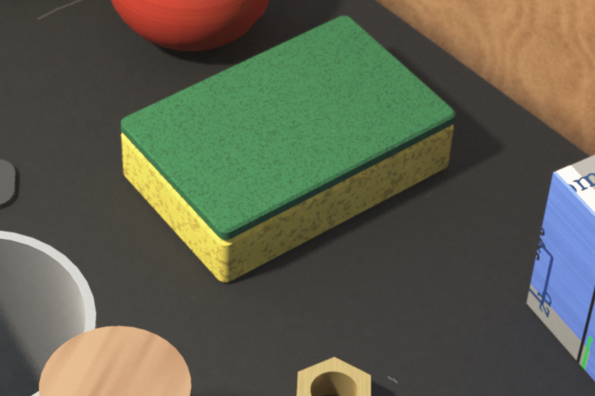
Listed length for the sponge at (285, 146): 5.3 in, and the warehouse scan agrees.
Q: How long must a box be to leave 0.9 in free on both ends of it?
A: 7.1 in
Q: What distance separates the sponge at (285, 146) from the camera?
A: 30.5 in
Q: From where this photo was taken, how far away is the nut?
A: 28.4 in
